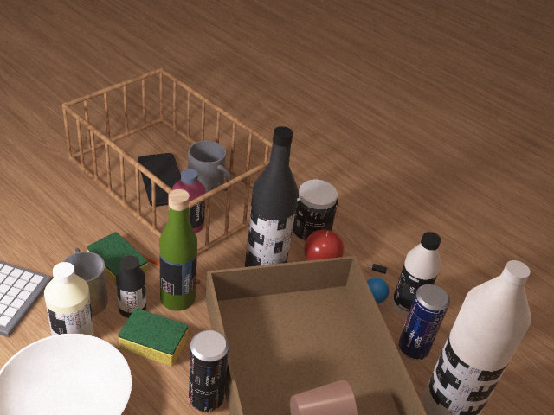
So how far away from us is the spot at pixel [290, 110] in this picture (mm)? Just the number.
1632
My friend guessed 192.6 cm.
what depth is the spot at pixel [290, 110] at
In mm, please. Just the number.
1632
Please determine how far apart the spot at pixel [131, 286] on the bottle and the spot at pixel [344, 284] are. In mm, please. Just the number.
382
